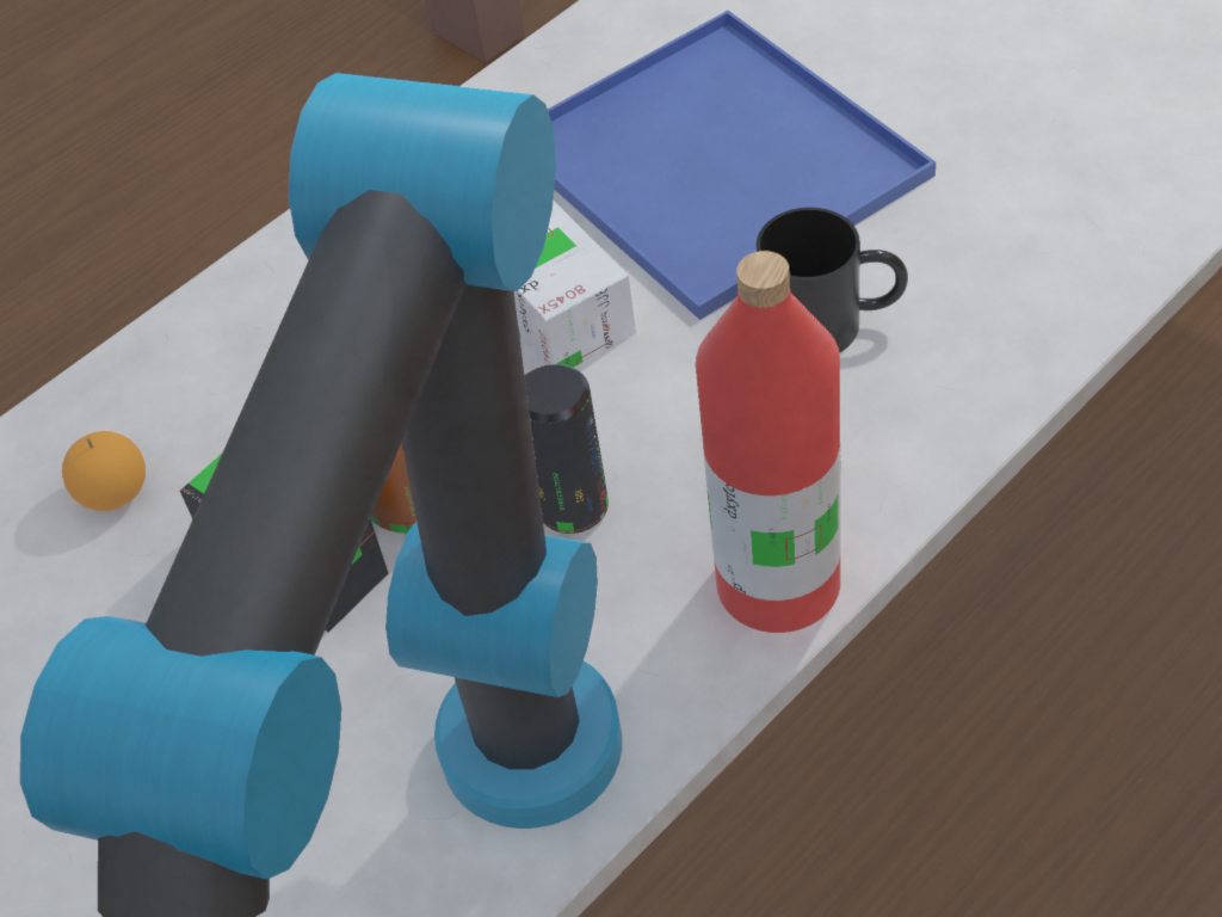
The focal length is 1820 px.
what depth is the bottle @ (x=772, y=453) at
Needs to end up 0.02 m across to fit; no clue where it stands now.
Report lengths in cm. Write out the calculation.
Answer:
Real span ≈ 8.5 cm
Endpoints: (704, 442), (840, 441)
Apparent span = √((840 - 704)² + (442 - 441)²) = 136 px
Distance from the camera = focal length × real span / apparent span = 1820 × 8.5 / 136 = 113.8 cm
